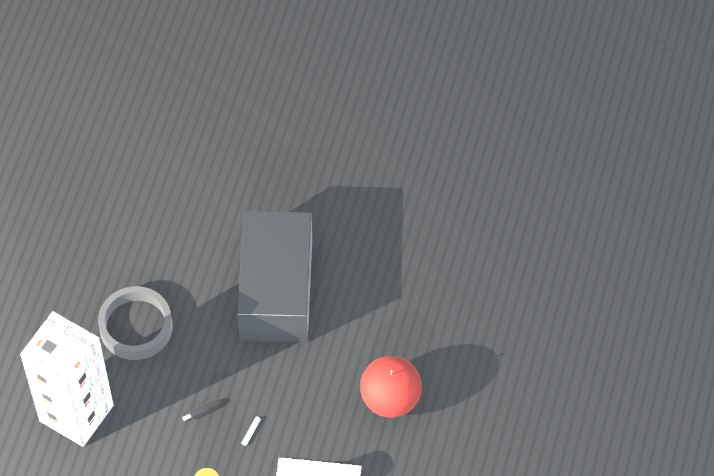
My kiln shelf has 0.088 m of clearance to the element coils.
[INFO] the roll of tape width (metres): 0.1
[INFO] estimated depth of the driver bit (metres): 2.9
